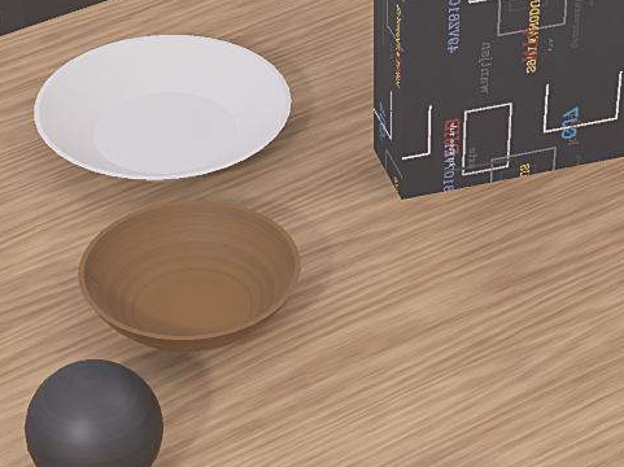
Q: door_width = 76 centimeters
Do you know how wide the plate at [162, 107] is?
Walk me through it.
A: Distance ≈ 119.8 cm
Endpoints: (34, 108), (289, 108)
Size in the image = 289 − 34 = 255 px
Focal length ≈ 1990 px
Actual size = distance × size in the image ÷ focal length = 119.8 × 255 ÷ 1990 = 15.4 cm
